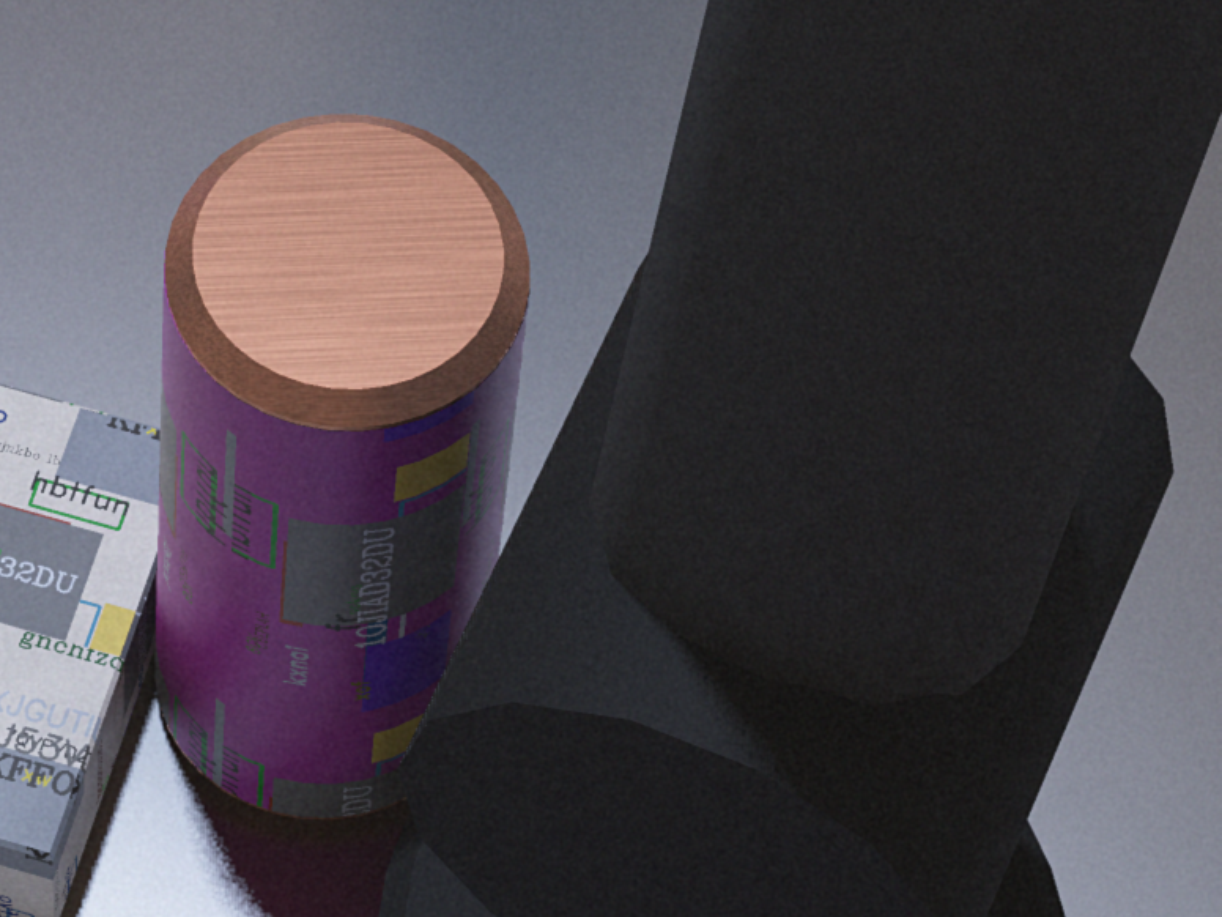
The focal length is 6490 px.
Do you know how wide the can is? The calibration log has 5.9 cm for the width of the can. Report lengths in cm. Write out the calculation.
Physical span = 5.9 cm (from the question)
No estimate is needed, so the answer is 5.9 cm.
